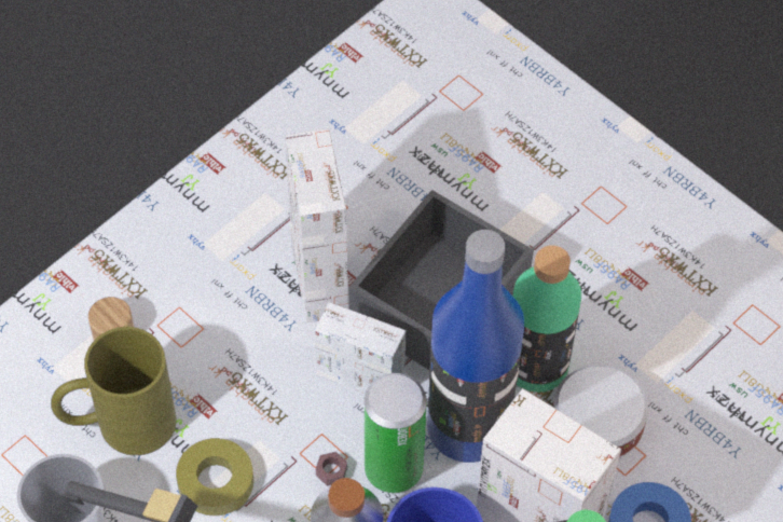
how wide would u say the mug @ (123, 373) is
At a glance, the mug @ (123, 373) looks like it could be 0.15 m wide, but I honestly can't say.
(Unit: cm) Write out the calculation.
Distance ≈ 175.1 cm
Edge pixels: (84, 366), (175, 413)
Apparent size = √((175 - 84)² + (413 - 366)²) = 102 px
Focal length ≈ 1990 px
True size = distance × apparent size / focal length = 175.1 × 102 / 1990 = 9.0 cm
